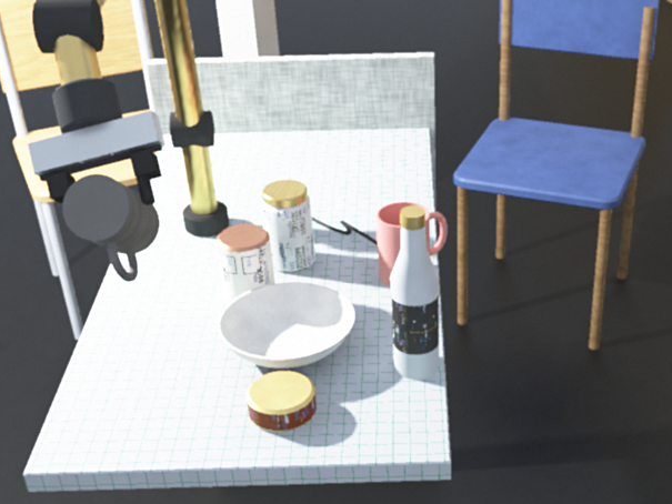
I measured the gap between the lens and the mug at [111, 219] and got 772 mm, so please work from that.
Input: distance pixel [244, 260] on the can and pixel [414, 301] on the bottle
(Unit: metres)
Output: 0.204
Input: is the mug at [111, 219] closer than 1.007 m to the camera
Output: yep
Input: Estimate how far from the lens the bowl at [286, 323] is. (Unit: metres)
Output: 1.084
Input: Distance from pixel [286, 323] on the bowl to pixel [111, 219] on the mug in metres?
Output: 0.331
